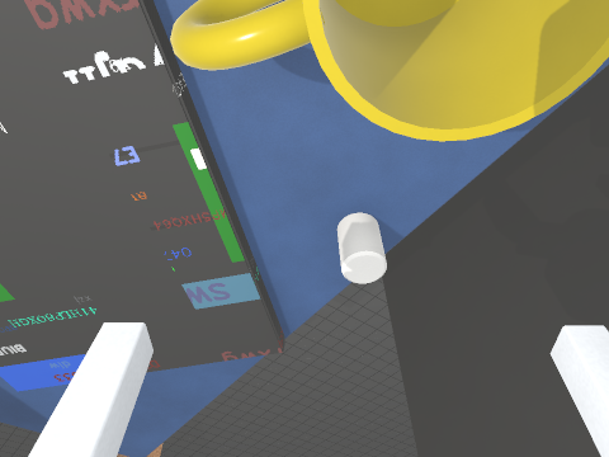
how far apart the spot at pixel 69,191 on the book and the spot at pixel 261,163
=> Approximately 0.08 m
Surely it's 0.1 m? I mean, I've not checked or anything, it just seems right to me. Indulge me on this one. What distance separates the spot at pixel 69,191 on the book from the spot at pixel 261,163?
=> Approximately 0.08 m
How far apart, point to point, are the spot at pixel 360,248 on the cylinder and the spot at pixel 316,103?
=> Approximately 0.062 m
